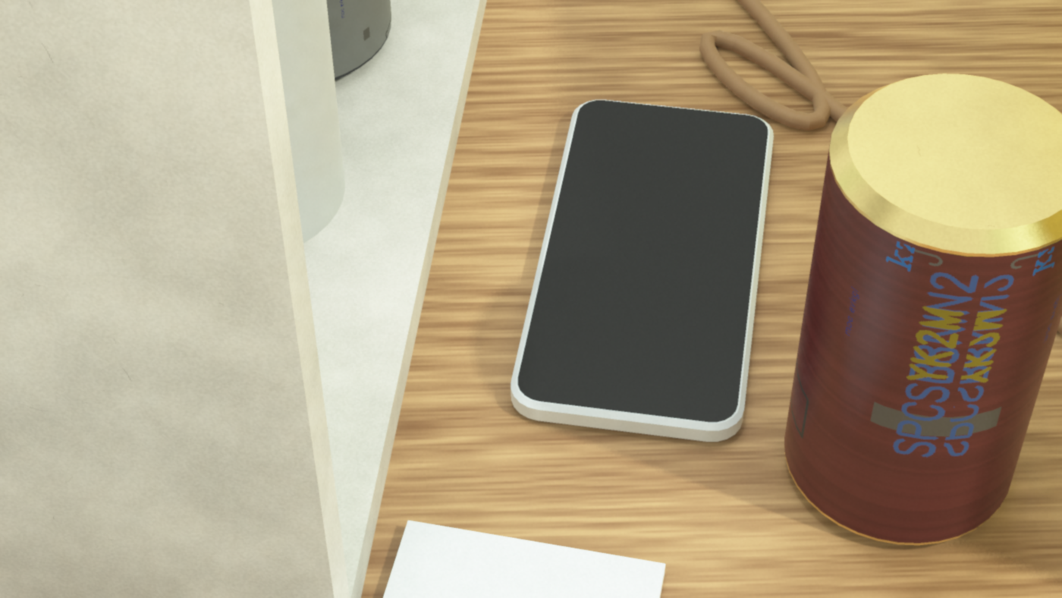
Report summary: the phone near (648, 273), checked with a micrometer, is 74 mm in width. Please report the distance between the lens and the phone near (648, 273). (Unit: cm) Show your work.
True size = 7.4 cm (your figure)
Opposite edges: (540, 257), (757, 281)
Size in the image = √((757 − 540)² + (281 − 257)²) = 218 px
Focal length ≈ 1790 px
Distance = focal length × true size ÷ size in the image = 1790 × 7.4 ÷ 218 = 60.8 cm
